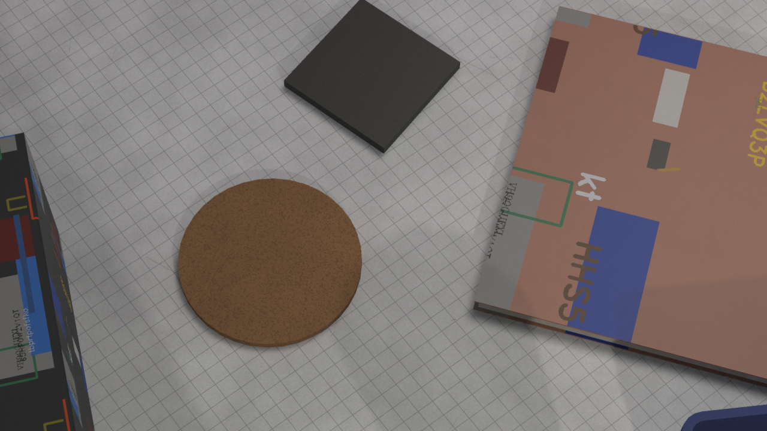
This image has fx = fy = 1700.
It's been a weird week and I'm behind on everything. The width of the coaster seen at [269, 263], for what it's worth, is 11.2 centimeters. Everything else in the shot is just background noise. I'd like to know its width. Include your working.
Actual size = 11.2 cm (your figure)
Answer: 11.2 cm
